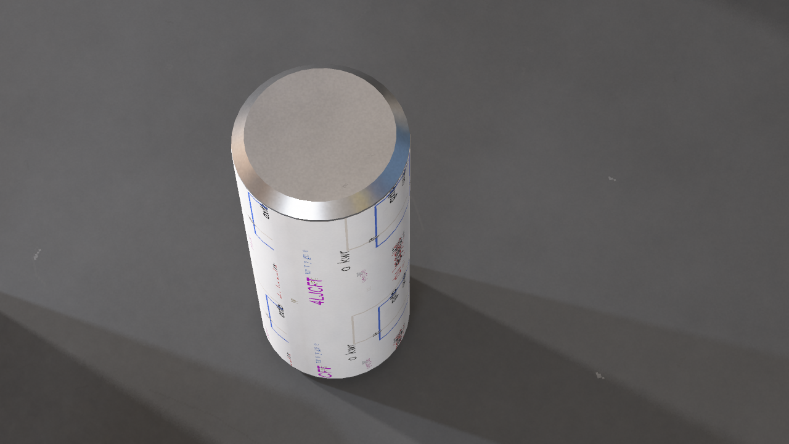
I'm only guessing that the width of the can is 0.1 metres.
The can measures 0.05 metres across.
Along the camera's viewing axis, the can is 0.51 metres out.
